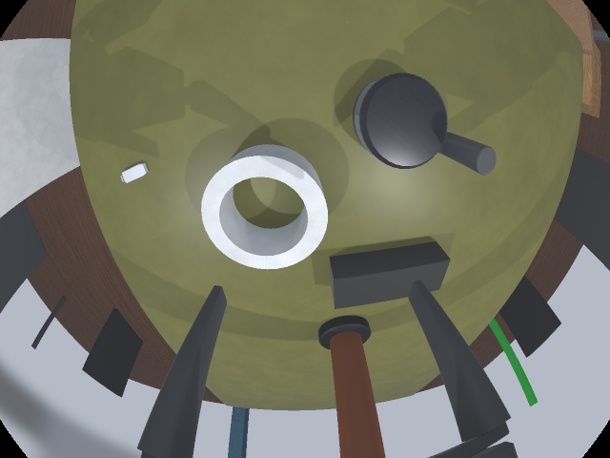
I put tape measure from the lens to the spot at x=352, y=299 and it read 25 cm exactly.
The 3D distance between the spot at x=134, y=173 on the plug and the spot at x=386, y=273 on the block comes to 30 cm.
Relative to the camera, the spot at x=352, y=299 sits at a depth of 25 cm.
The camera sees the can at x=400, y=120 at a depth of 15 cm.
